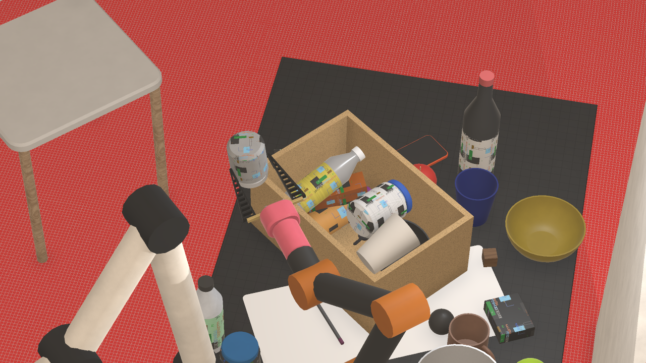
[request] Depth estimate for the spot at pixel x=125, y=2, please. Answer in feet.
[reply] 17.1 feet
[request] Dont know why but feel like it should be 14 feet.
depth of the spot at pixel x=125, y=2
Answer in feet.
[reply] 17.1 feet
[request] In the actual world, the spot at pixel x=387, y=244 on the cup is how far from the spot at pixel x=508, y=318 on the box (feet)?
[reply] 0.9 feet
